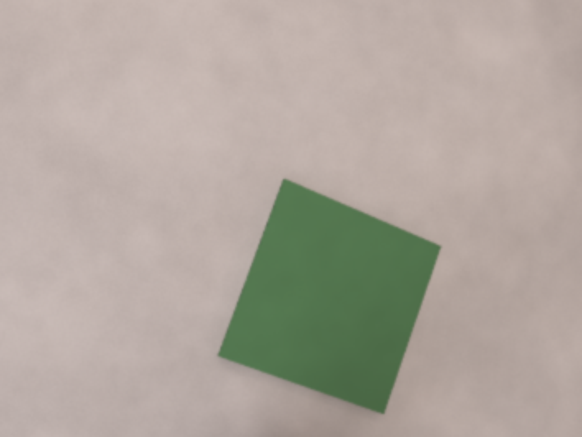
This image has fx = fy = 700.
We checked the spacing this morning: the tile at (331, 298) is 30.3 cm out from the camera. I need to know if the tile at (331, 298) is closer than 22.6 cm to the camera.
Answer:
Nope
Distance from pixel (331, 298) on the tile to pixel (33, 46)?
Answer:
The segment joining pixel (331, 298) on the tile and pixel (33, 46) has a length of 15.8 cm.
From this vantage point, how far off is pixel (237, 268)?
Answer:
Relative to the camera, pixel (237, 268) sits at a depth of 29.3 cm.
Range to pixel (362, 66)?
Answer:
In camera coordinates, pixel (362, 66) has a depth of 31.5 cm.
